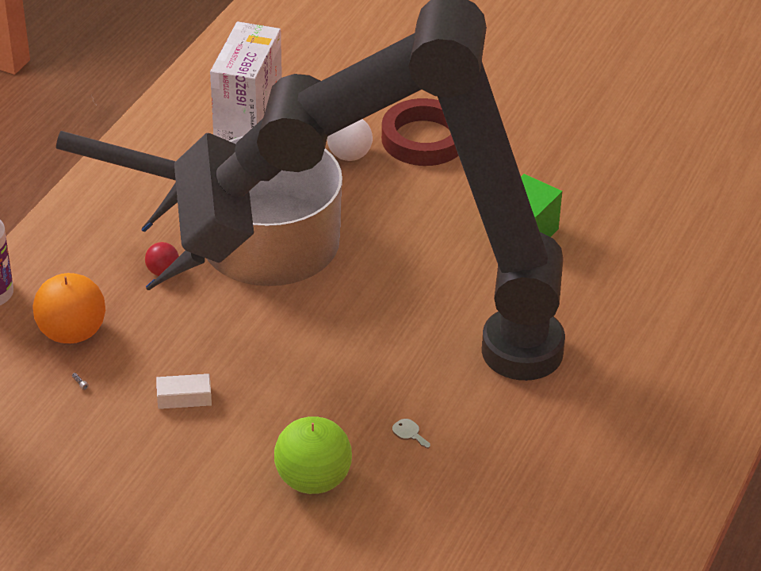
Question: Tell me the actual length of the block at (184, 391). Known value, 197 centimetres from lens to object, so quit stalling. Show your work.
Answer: Depth: about 197.0 cm, as given
Edges: (157, 393), (210, 389)
Apparent span = sqrt((210 - 157)^2 + (393 - 389)^2) = 53 px
Focal length: about 1960 px
Actual span = depth * apparent span / focal length = 197.0 * 53 / 1960 = 5.3 cm
